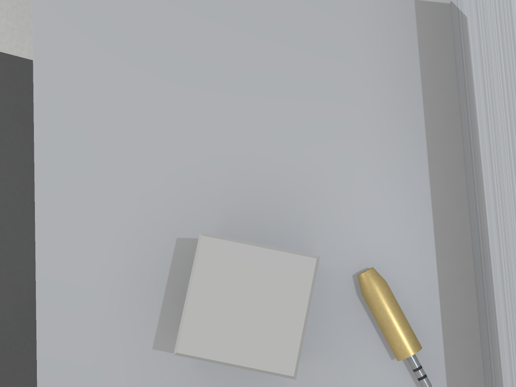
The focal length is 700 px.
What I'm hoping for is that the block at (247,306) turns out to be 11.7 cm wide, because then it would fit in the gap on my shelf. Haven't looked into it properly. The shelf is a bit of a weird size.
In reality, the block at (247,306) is 3.9 cm wide.
